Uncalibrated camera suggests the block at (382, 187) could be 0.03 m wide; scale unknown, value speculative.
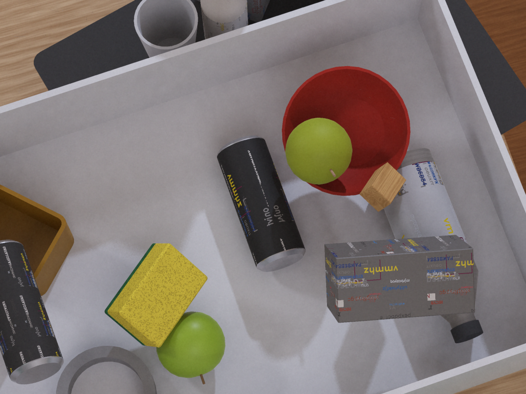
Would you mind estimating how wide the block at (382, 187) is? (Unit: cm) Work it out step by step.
Distance from the camera ≈ 158.9 cm
Edge pixels: (368, 202), (397, 171)
Size in the image = √((397 − 368)² + (202 − 171)²) = 42 px
Focal length ≈ 1620 px
Real size = distance from the camera × size in the image / focal length = 158.9 × 42 / 1620 = 4.1 cm
